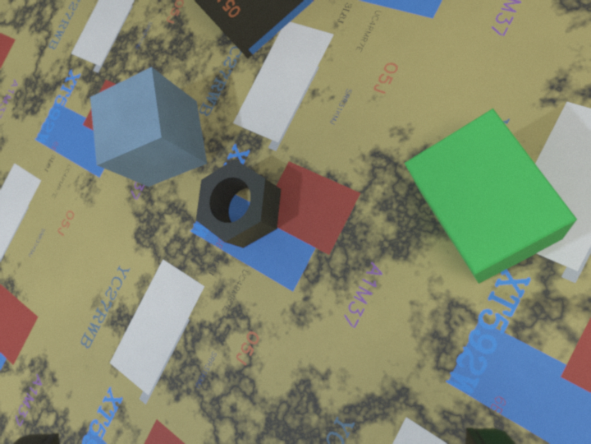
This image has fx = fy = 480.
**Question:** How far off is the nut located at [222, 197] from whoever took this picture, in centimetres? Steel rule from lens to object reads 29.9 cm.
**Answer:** 29.9

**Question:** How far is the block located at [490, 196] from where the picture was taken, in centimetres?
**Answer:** 20.2

